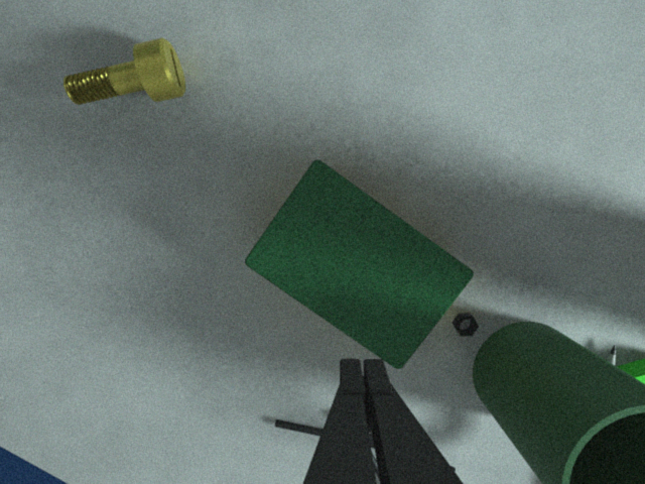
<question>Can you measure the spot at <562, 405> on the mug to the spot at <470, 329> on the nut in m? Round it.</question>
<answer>0.08 m</answer>
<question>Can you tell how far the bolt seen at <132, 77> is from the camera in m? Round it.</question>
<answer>0.22 m</answer>
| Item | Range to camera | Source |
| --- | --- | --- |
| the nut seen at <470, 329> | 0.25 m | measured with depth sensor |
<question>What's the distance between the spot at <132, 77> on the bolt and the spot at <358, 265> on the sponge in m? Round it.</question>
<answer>0.15 m</answer>
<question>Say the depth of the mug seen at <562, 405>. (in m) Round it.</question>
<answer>0.17 m</answer>
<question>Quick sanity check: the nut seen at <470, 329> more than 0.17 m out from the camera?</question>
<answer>yes</answer>
